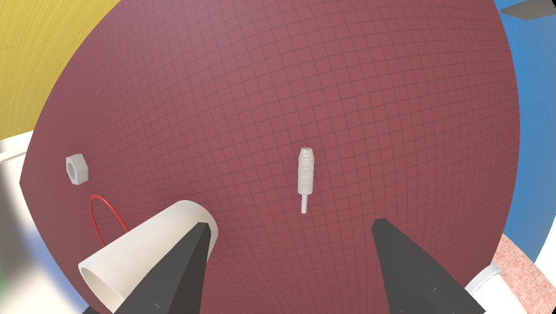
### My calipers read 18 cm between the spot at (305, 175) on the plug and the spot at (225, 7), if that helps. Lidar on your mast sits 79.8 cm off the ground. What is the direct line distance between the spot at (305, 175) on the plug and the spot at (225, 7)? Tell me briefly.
I get 18 cm.

